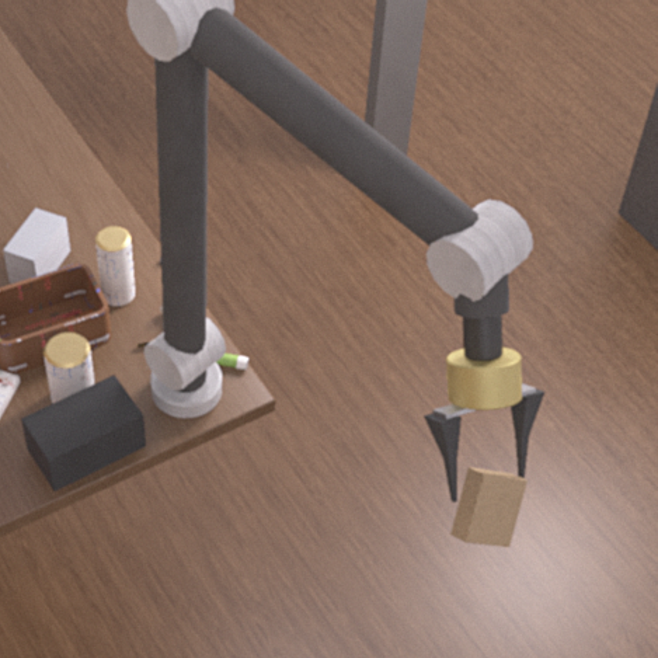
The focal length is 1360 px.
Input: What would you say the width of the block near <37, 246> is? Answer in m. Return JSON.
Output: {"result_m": 0.09}
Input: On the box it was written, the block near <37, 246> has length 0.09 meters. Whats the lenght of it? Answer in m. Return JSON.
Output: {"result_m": 0.09}
